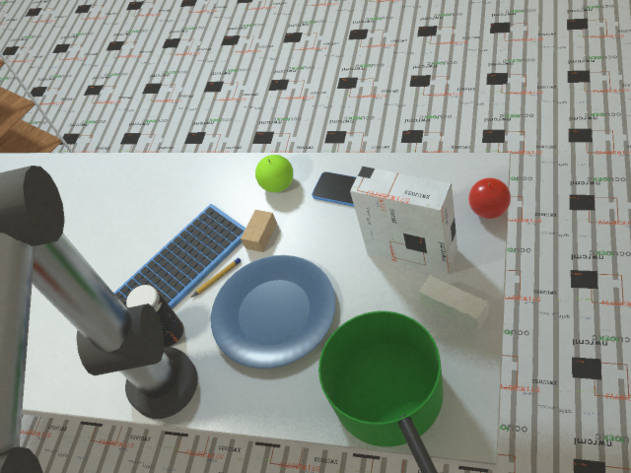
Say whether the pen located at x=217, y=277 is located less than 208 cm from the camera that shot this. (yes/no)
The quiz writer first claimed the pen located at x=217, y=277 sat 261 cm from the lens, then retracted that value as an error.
yes

